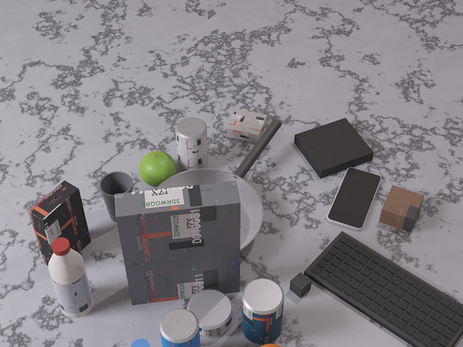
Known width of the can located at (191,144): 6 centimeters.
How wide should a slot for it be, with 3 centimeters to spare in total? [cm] That would be 9 centimeters.
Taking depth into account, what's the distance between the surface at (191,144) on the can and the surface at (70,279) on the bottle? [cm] Straight line: 38 centimeters.
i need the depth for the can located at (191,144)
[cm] The depth is 150 centimeters.
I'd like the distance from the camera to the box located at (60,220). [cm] It's 134 centimeters away.
